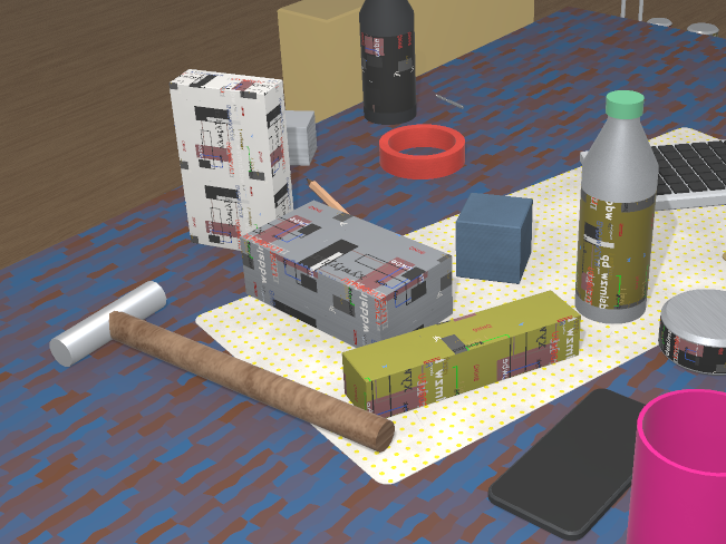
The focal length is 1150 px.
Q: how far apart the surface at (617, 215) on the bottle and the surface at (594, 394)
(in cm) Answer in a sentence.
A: Measured in 3D, the distance from the surface at (617, 215) on the bottle to the surface at (594, 394) is 15.1 centimetres.
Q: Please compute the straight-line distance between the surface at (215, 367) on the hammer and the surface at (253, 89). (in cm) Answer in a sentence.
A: From the surface at (215, 367) on the hammer to the surface at (253, 89) it is 26.8 centimetres.
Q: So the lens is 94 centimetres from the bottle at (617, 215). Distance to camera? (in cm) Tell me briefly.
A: The bottle at (617, 215) is at a depth of 94 centimetres.
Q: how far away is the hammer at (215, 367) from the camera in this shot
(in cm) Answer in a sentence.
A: Measured from the camera, the hammer at (215, 367) is 92.9 centimetres away.
